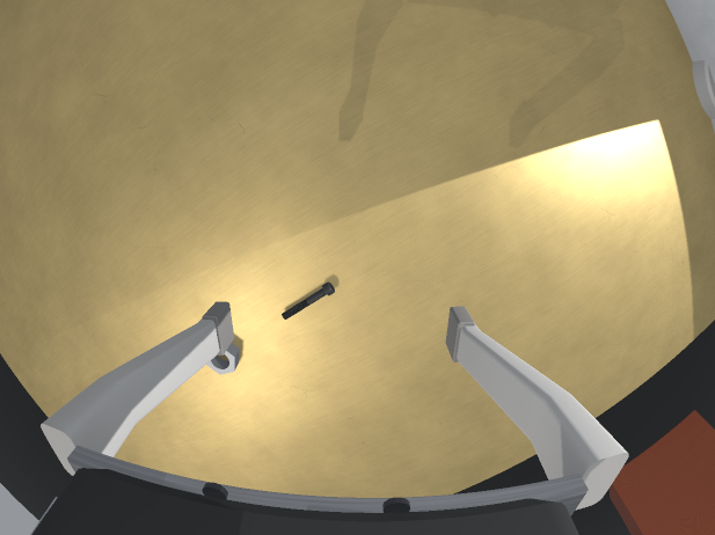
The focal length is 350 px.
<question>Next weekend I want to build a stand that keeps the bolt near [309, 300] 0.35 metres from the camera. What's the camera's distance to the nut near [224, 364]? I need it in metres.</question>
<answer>0.278 metres</answer>
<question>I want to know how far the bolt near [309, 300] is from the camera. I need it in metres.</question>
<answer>0.257 metres</answer>
